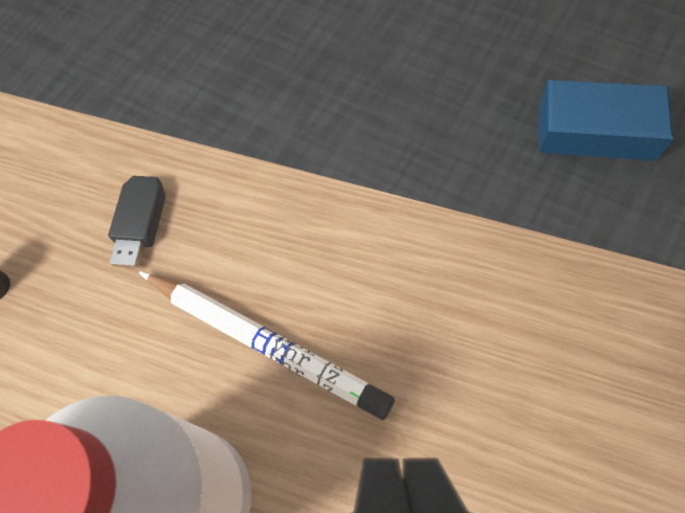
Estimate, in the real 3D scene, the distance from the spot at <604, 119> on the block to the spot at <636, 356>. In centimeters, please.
10.1
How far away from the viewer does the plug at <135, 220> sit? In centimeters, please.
26.3
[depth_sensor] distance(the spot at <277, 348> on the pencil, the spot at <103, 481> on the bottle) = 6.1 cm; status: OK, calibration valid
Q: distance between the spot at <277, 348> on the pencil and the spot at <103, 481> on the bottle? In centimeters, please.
6.1
